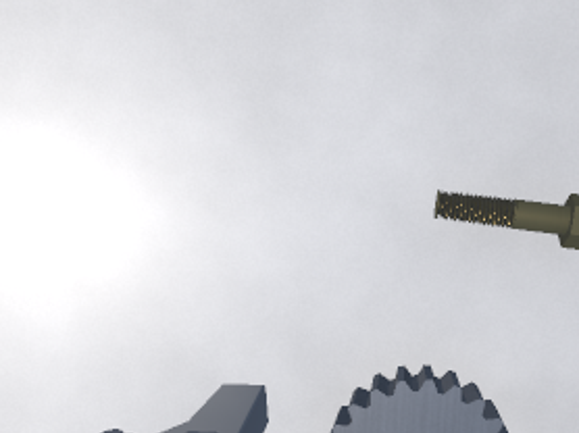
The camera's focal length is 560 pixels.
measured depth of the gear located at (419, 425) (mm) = 136
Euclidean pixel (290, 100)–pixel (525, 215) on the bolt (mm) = 71
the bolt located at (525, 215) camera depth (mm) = 139
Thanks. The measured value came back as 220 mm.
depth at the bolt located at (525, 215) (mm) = 220
